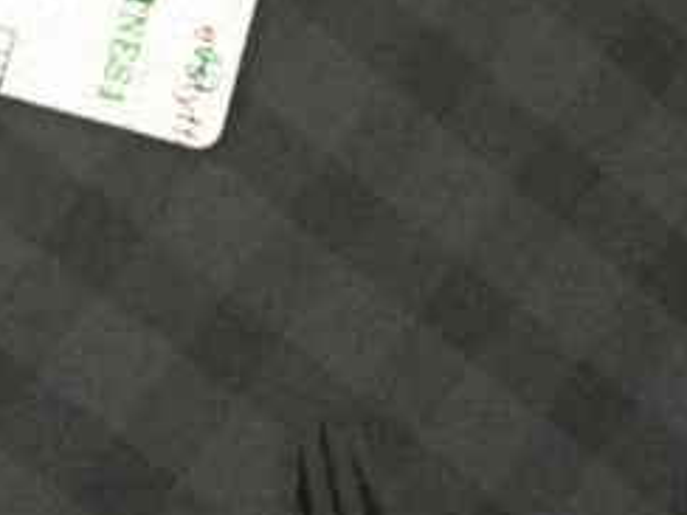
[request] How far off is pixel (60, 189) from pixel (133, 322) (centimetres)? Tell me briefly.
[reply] That's roughly 2.2cm.
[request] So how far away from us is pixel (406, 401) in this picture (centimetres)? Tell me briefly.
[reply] Somewhere near 13.1cm.
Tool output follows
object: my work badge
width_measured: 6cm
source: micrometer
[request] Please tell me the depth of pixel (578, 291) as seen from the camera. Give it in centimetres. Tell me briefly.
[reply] It's about 13.8cm away.
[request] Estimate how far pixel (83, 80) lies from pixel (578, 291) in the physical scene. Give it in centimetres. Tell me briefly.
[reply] Around 8.2cm, point to point.
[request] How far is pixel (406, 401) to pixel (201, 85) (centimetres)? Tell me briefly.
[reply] Estimated: 5.6cm.
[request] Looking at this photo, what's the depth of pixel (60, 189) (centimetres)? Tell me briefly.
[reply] It's roughly 11.5cm from the lens.
